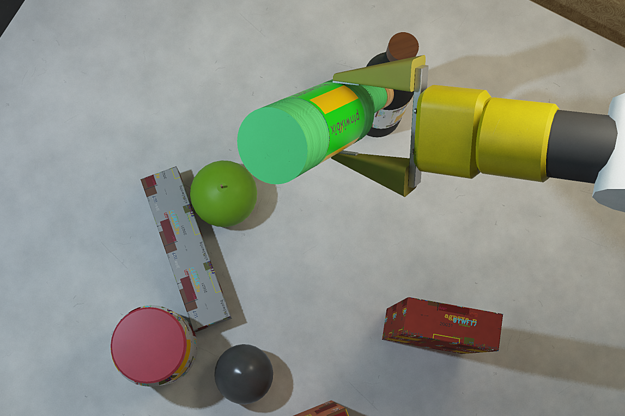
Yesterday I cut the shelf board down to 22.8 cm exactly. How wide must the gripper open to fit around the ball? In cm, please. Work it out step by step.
Depth ≈ 95.5 cm
Edges: (222, 353), (264, 394)
Apparent size = √((264 − 222)² + (394 − 353)²) = 59 px
Focal length ≈ 860 px
True size = depth × apparent size / focal length = 95.5 × 59 / 860 = 6.6 cm
